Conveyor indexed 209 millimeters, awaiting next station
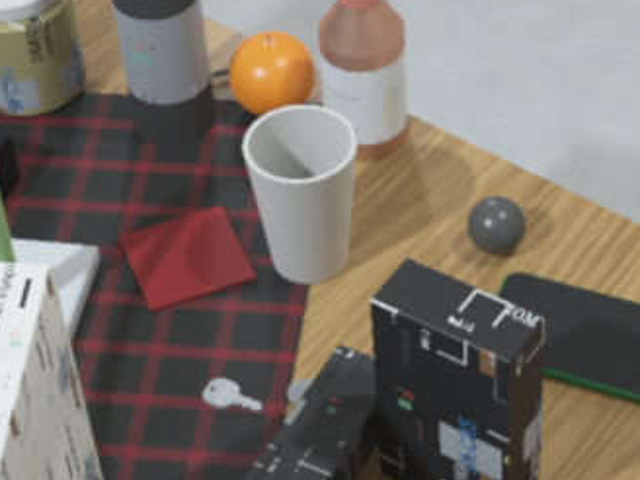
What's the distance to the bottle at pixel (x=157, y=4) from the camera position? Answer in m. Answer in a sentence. The bottle at pixel (x=157, y=4) sits 1.309 meters from the camera.
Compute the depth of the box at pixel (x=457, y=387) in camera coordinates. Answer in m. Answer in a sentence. Along the camera's viewing axis, the box at pixel (x=457, y=387) is 1.078 meters out.
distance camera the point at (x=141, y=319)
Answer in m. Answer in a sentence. The camera is separated from the point at (x=141, y=319) by 1.286 meters.
